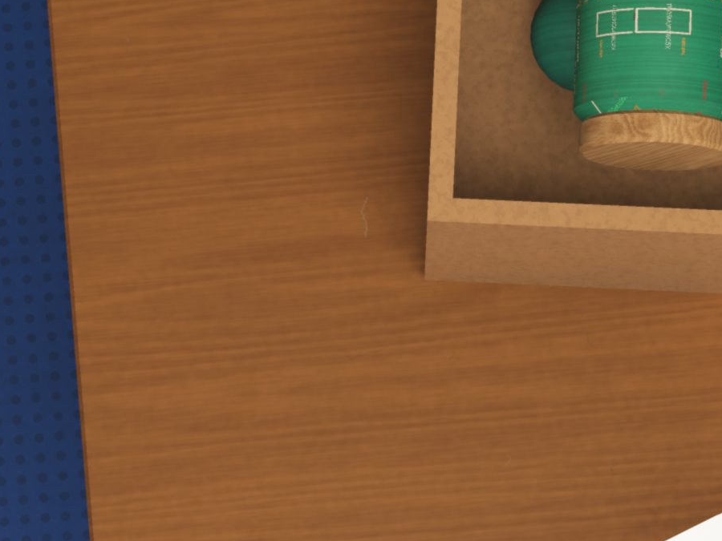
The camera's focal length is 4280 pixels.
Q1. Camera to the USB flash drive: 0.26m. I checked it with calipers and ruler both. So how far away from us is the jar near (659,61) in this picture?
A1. Around 1.94m

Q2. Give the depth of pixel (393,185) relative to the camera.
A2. Around 2.1m

